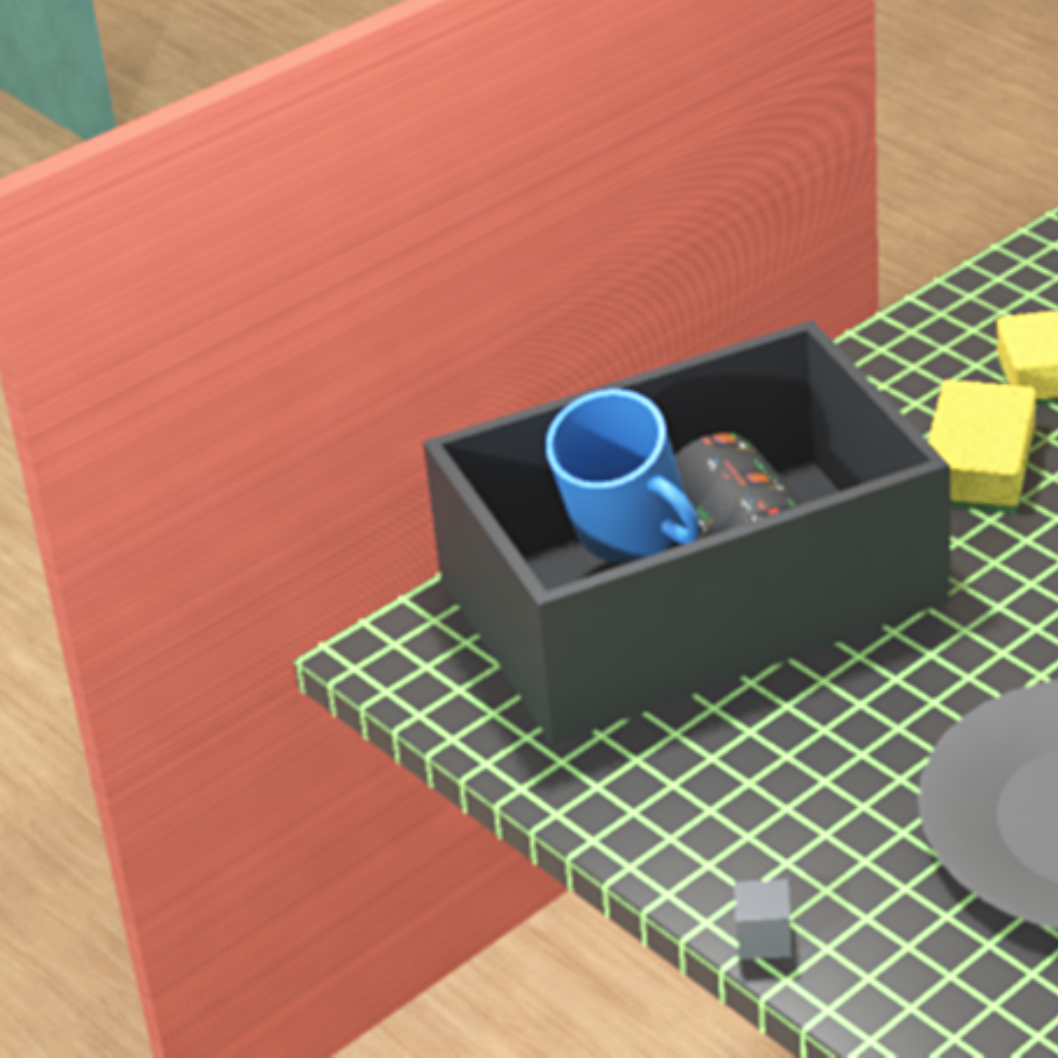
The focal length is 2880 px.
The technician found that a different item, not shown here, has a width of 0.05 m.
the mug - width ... 0.08 m
